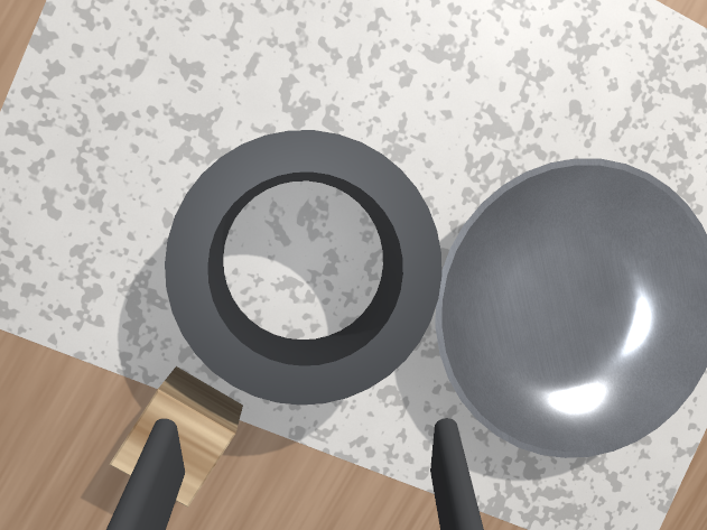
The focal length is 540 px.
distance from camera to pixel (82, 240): 24.6 cm.
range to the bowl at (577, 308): 27.2 cm.
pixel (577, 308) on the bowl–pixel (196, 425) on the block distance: 18.9 cm.
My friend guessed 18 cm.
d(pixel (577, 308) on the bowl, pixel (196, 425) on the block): 18.9 cm.
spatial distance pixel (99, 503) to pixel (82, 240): 12.5 cm.
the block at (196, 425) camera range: 22.2 cm.
